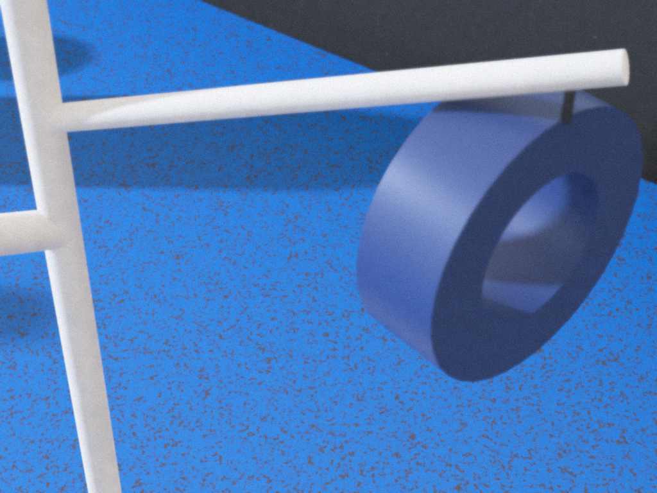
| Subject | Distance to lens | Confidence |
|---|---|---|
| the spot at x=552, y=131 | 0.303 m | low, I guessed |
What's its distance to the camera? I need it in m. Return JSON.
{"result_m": 0.202}

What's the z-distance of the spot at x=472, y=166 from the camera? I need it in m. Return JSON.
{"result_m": 0.2}

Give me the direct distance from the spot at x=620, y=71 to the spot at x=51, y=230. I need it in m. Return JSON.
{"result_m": 0.125}

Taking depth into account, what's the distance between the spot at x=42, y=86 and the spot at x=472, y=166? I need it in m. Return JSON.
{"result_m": 0.089}

